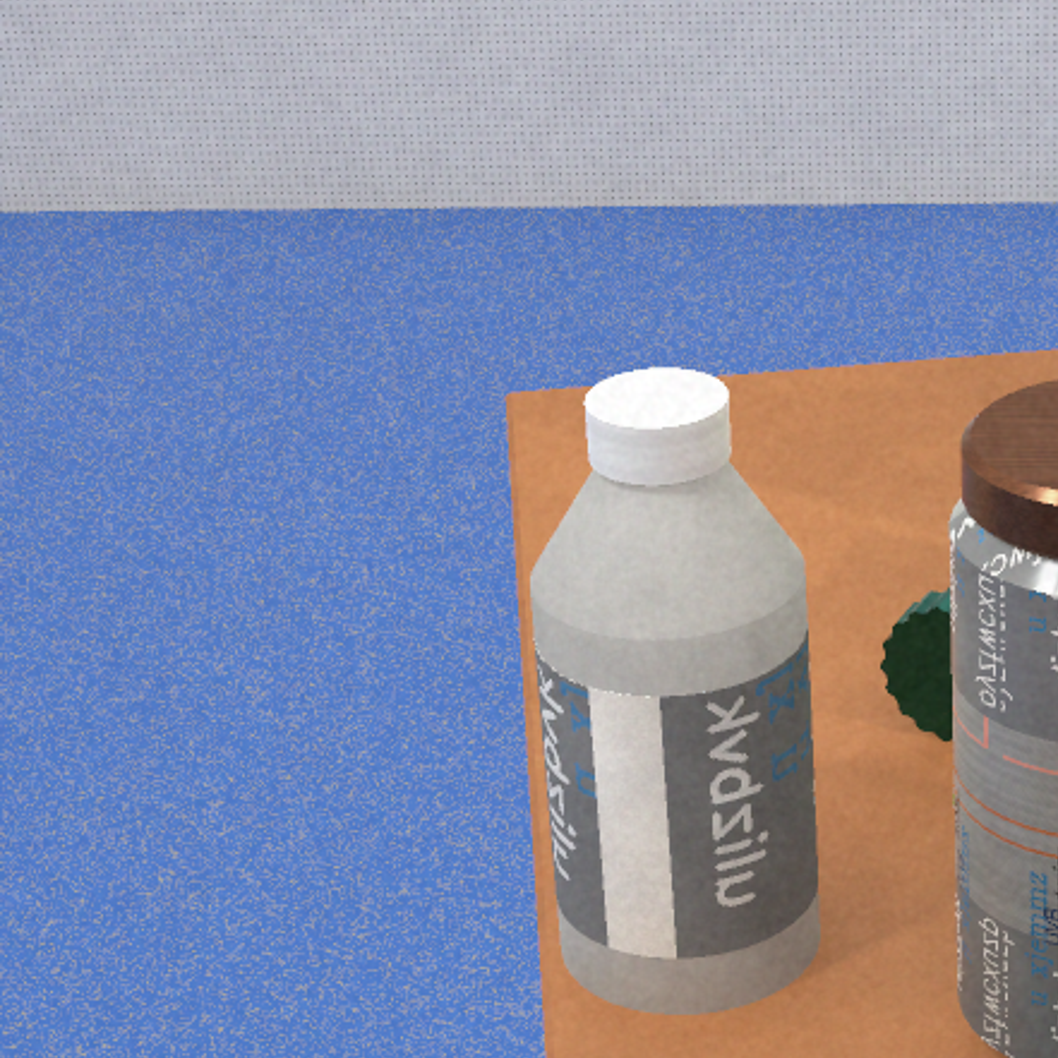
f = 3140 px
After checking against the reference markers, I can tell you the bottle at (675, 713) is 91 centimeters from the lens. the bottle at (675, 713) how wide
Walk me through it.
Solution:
Distance from the camera: about 91.0 cm (given)
Opposite edges: (540, 697), (808, 685)
Span in pixels = sqrt((808 - 540)^2 + (697 - 685)^2) = 268 px
Real span = distance from the camera * span in pixels / focal length = 91.0 * 268 / 3140 = 7.8 cm
